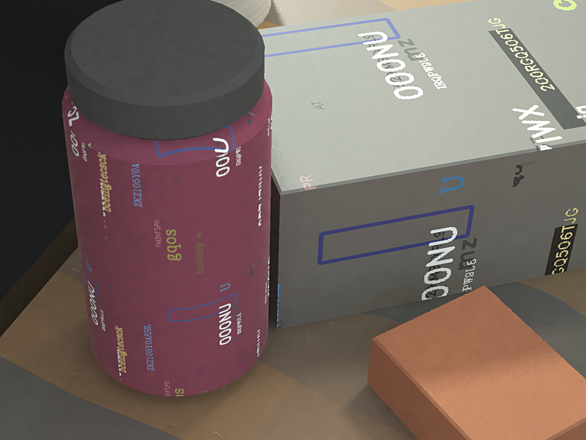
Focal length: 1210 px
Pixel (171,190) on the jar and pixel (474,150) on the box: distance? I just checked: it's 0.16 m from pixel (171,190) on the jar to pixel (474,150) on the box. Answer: 0.16 m
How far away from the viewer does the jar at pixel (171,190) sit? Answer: 0.462 m
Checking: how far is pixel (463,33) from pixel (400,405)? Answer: 0.205 m
